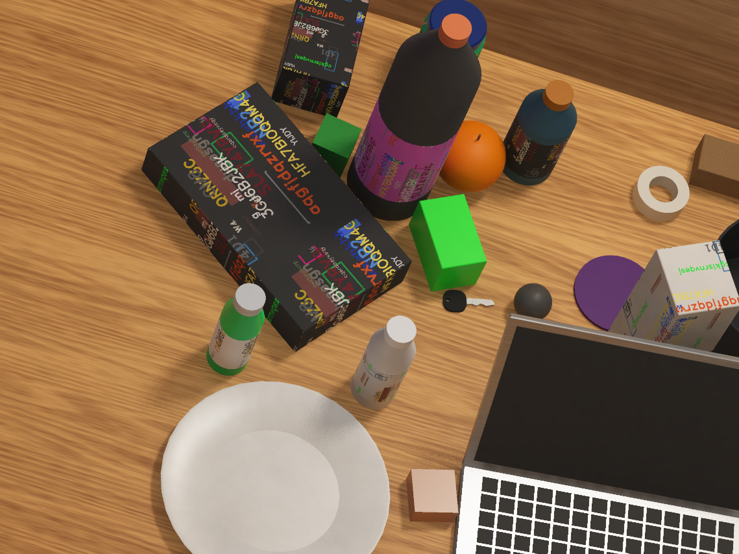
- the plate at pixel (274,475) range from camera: 11.3 ft
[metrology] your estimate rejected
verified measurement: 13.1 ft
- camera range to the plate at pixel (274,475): 13.1 ft
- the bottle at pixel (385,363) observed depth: 13 ft
